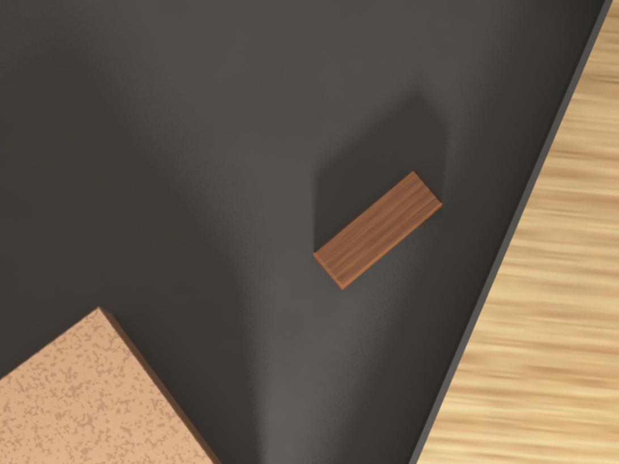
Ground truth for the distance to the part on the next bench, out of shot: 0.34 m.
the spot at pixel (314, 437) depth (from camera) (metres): 1.45
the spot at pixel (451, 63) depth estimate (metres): 1.47
